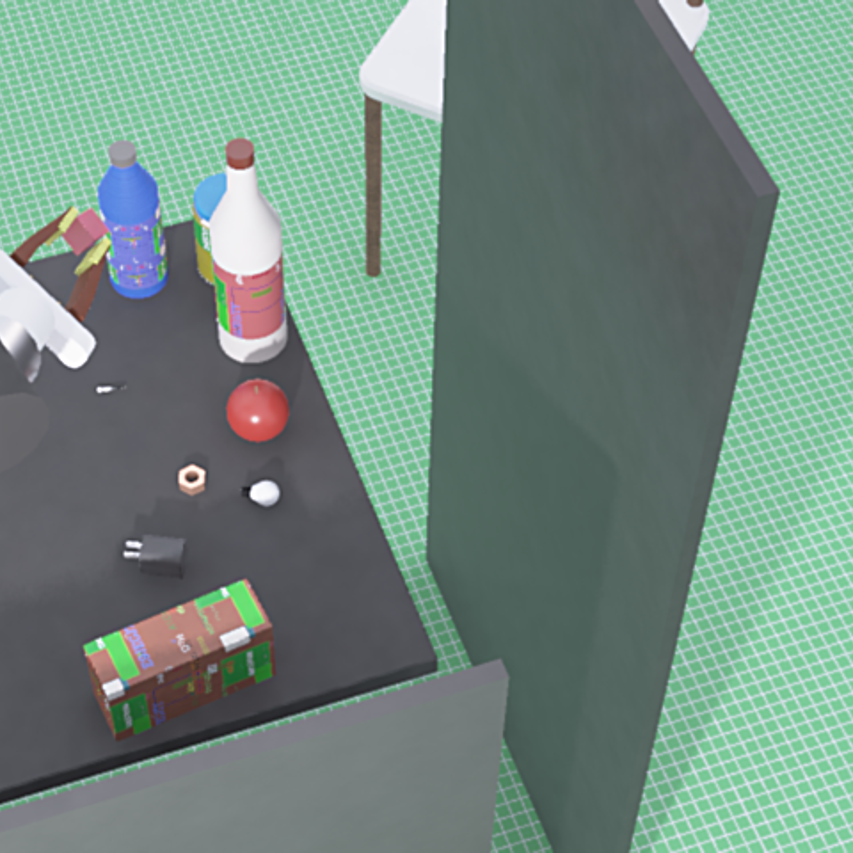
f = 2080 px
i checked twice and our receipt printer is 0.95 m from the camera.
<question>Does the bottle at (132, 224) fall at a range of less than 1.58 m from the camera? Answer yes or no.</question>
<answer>no</answer>
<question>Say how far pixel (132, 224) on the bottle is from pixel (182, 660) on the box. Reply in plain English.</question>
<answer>The 3D distance between pixel (132, 224) on the bottle and pixel (182, 660) on the box comes to 0.54 m.</answer>
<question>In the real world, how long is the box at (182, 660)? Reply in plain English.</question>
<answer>The true length of the box at (182, 660), not its pixel size, is 0.18 m.</answer>
